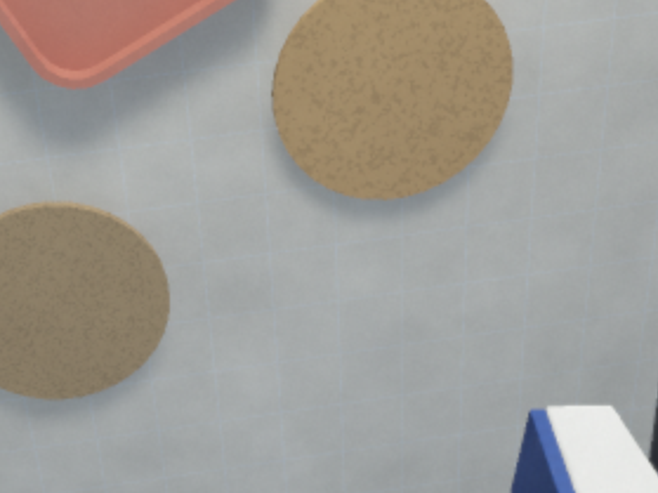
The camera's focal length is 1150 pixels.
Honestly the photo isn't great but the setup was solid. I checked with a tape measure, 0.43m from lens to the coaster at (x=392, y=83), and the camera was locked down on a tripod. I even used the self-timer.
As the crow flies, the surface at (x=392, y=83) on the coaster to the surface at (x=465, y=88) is 0.03m.
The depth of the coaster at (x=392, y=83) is 0.43m.
